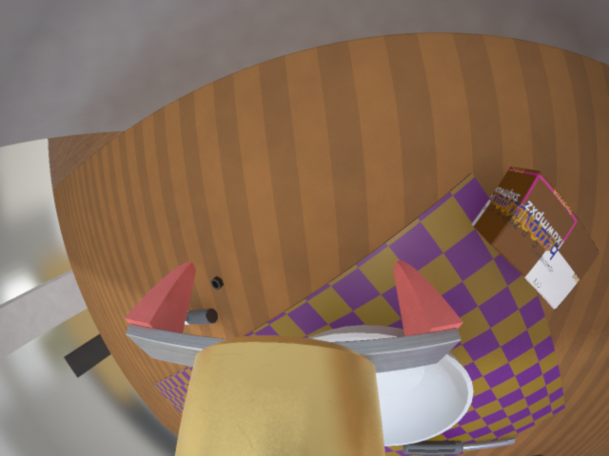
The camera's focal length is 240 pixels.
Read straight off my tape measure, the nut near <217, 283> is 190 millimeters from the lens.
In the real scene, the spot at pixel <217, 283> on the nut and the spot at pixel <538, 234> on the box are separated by 213 millimeters, point to point.
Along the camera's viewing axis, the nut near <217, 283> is 190 millimeters out.
